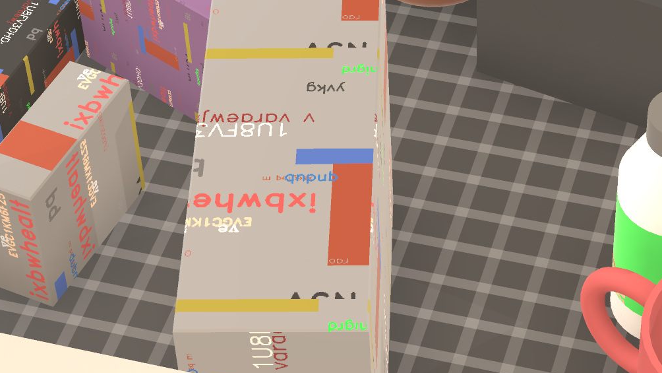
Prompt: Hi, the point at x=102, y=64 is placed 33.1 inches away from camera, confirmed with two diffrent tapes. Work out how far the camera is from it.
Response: The distance from the camera to the point at x=102, y=64 is 33.1 inches.

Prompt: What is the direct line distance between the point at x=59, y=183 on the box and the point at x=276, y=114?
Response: The vector from the point at x=59, y=183 on the box to the point at x=276, y=114 has a length of 4.5 inches.

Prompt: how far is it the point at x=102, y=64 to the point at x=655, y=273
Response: Straight-line distance, the point at x=102, y=64 to the point at x=655, y=273: 9.6 inches.

